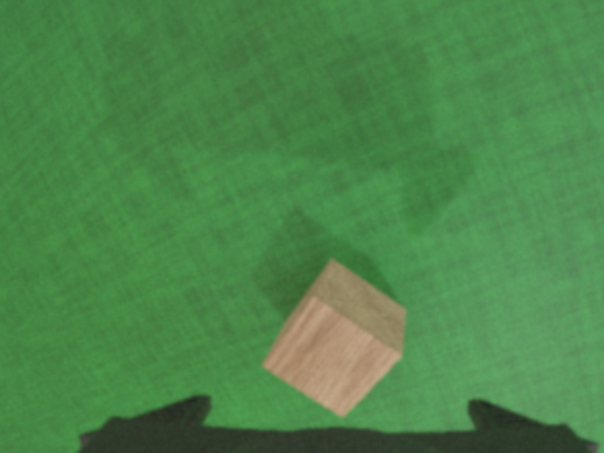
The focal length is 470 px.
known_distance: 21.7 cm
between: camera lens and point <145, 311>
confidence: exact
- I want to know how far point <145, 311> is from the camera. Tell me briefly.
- 21.7 cm.
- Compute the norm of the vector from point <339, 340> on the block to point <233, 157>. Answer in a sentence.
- I get 8.1 cm.
